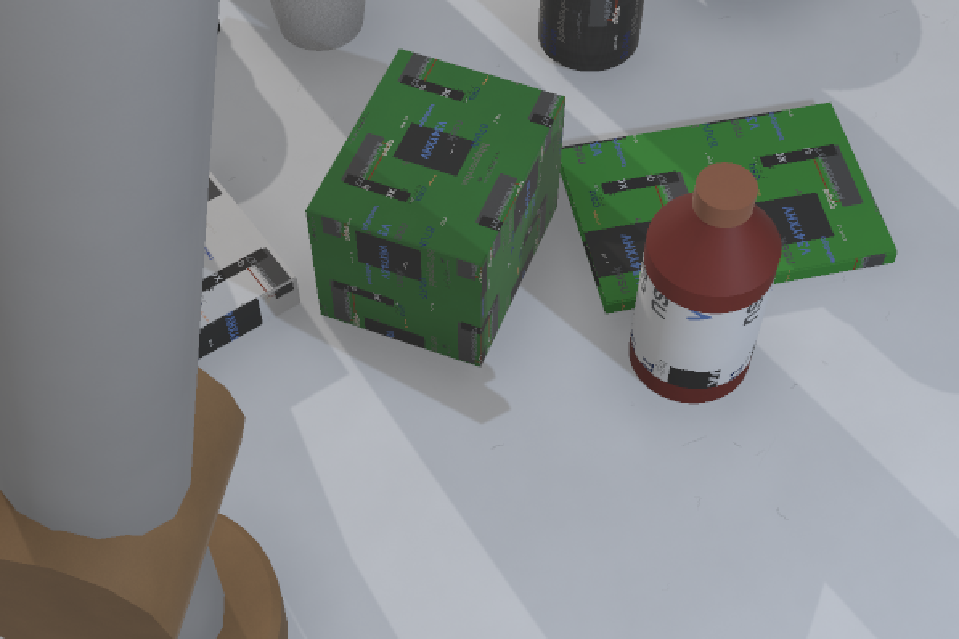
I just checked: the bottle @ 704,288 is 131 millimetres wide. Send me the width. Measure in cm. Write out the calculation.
Physical size ≈ 13.1 cm (from the question)
So the width is 13.1 cm.
